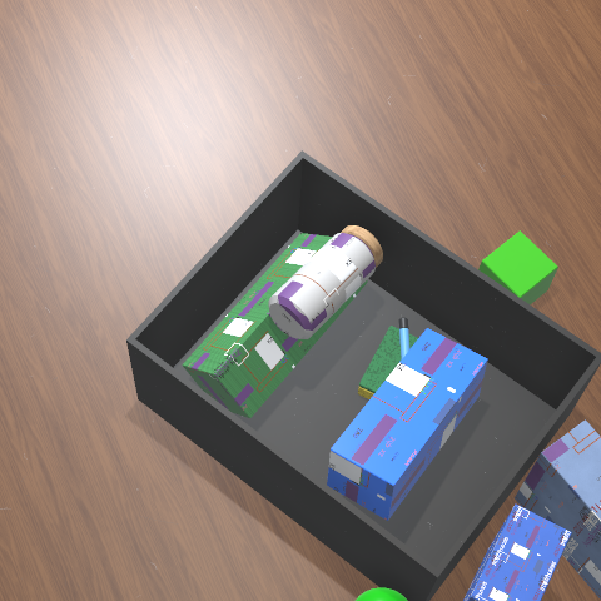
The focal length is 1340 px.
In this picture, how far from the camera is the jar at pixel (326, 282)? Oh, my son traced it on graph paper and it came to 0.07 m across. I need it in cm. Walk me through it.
True size = 7.0 cm (as stated)
Endpoints: (307, 262), (345, 300)
Size in pixels = √((345 - 307)² + (300 - 262)²) = 54 px
Distance from the camera = focal length × true size / size in pixels = 1340 × 7.0 / 54 = 173.7 cm
